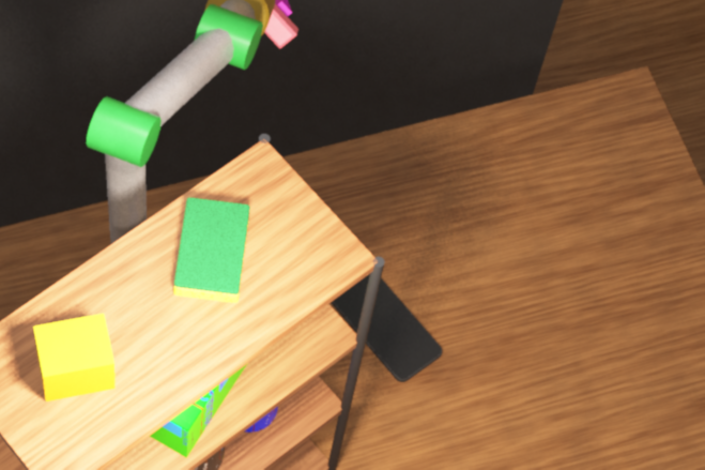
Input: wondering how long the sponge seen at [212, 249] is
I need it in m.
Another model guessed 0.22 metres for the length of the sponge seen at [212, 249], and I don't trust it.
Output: 0.1 metres
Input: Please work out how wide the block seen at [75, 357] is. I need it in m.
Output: 0.07 metres
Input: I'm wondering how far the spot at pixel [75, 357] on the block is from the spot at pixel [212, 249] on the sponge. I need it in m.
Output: 0.19 metres
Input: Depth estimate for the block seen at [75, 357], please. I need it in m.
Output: 1.9 metres
